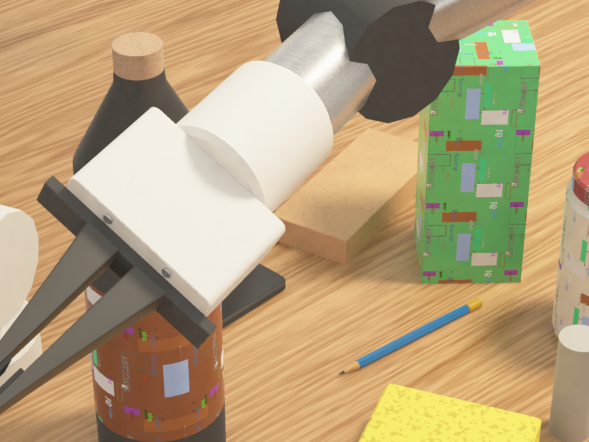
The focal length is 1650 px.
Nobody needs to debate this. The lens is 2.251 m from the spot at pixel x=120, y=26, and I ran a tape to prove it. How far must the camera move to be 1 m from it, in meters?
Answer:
1.251 m
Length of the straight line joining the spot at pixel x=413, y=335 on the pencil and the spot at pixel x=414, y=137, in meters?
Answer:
0.402 m
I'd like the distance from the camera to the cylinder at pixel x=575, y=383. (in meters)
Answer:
1.51 m
